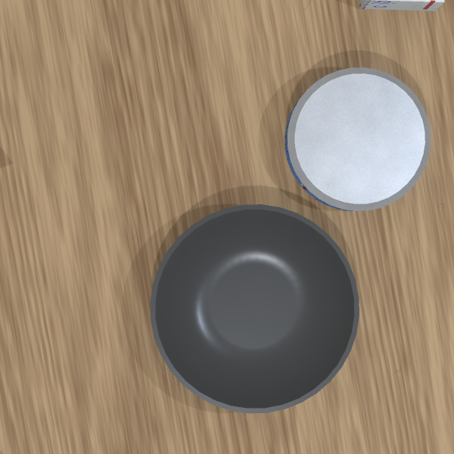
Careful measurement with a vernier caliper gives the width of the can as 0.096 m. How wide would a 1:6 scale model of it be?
Going by the figure you gave, it's 0.016 m.

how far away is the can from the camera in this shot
That's 0.944 m.

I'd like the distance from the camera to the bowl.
Depth: 0.98 m.

